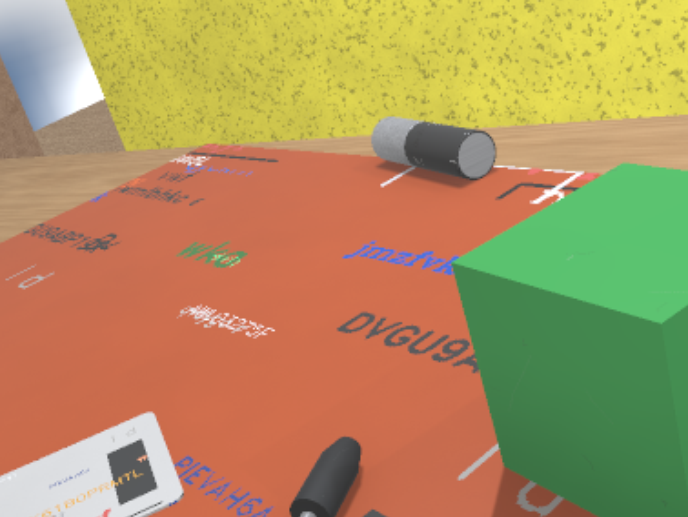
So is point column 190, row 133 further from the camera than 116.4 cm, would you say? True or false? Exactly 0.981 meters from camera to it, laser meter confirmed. False.
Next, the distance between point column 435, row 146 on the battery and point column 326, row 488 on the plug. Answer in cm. 21.7
